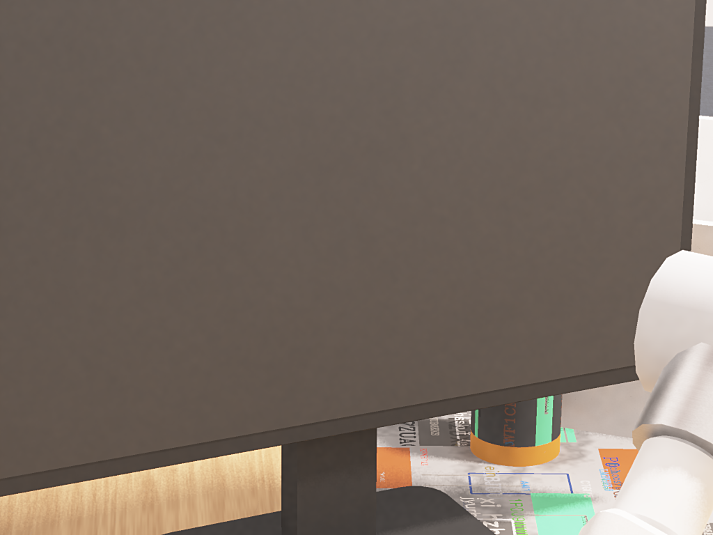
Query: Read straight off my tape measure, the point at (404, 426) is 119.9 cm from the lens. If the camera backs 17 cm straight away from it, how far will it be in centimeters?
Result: 136.9 cm
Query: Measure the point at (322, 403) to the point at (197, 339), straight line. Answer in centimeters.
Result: 7.5 cm
